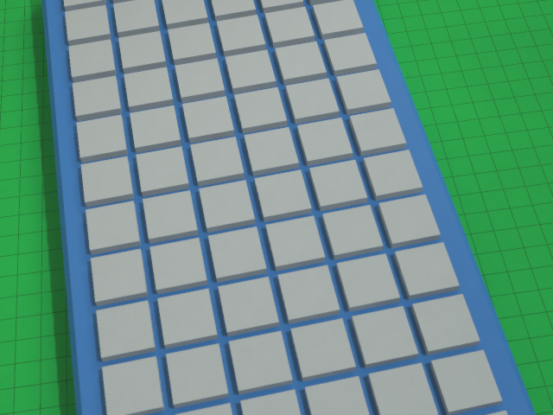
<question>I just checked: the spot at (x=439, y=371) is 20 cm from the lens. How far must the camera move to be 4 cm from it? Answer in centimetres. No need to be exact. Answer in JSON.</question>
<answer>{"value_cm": 16}</answer>
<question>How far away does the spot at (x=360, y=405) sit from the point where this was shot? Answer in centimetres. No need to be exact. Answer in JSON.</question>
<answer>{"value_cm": 20}</answer>
